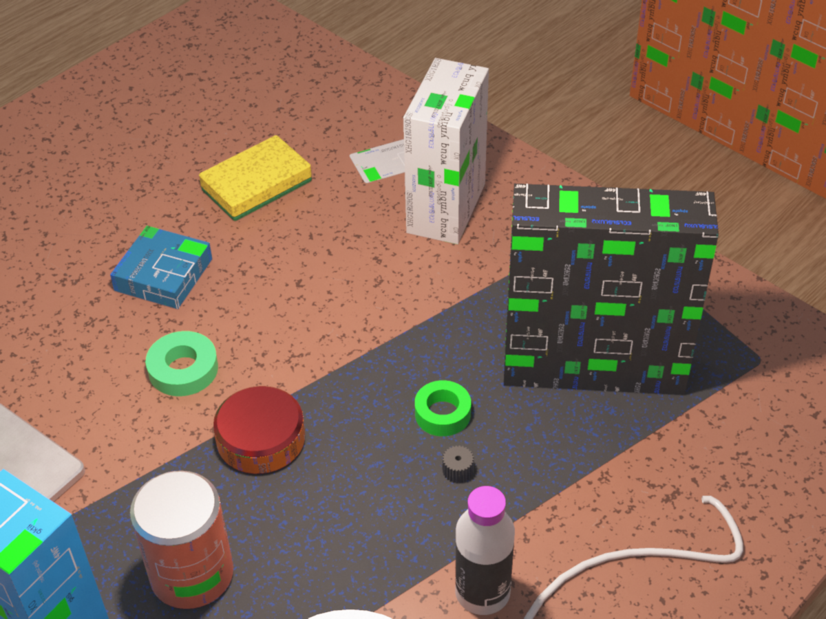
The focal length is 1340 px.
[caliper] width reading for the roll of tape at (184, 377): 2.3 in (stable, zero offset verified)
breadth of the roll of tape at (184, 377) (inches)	2.3
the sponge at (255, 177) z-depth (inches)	50.6
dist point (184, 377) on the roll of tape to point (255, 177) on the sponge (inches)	9.7
